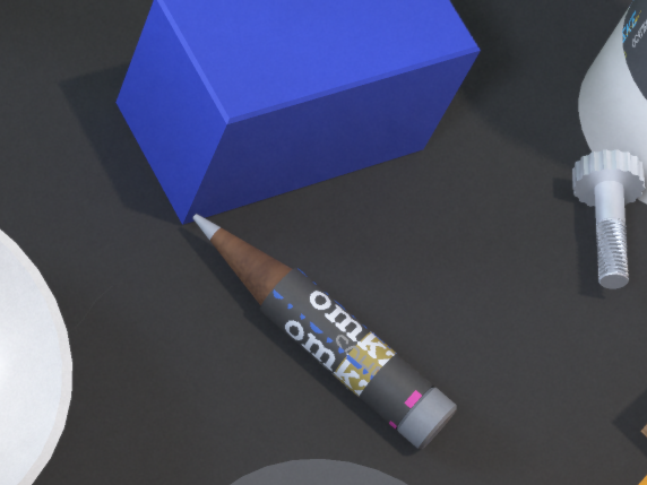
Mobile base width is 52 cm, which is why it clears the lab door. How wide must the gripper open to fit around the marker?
Around 2 cm
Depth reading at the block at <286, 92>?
Around 72 cm
